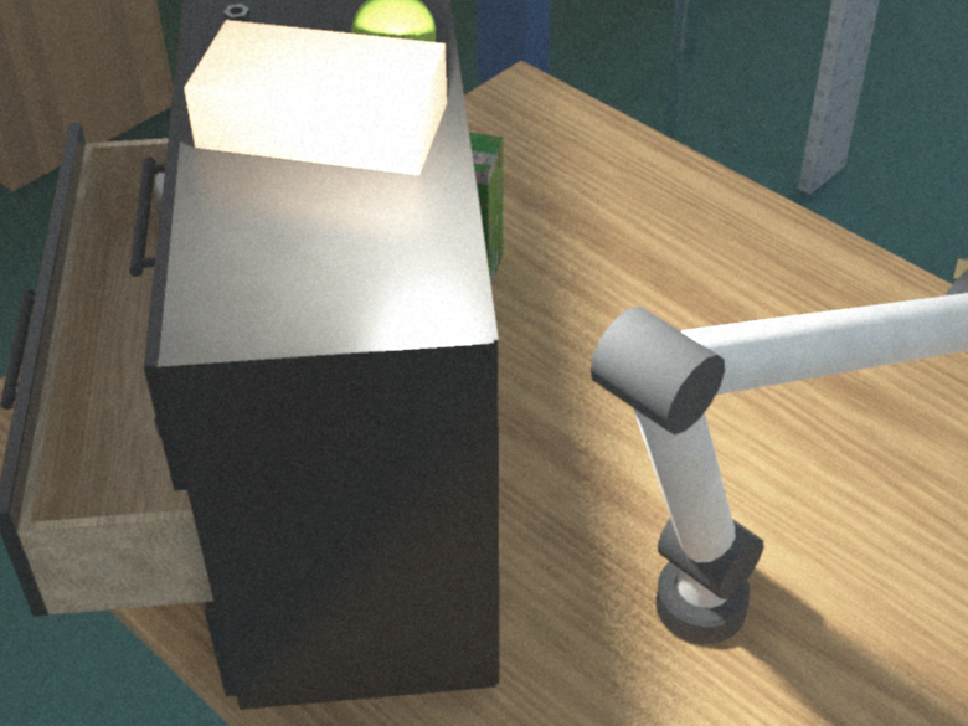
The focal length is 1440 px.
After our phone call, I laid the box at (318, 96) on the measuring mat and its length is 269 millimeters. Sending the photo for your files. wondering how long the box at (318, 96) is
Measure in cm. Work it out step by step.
Physical size ≈ 26.9 cm (as stated)
No estimate is needed, so the answer is 26.9 cm.
